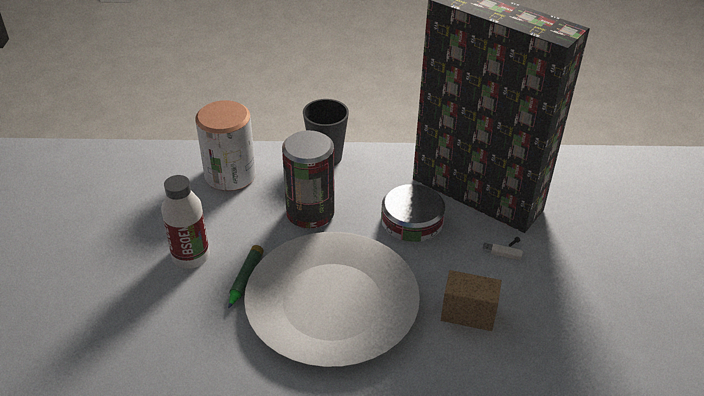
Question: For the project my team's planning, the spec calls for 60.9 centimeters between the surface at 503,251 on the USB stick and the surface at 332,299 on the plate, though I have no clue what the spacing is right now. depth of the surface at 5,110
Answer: roughly 226.2 centimeters

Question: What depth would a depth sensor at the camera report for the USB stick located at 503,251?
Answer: roughly 96.2 centimeters

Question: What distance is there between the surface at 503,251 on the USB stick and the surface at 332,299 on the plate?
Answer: roughly 23.4 centimeters

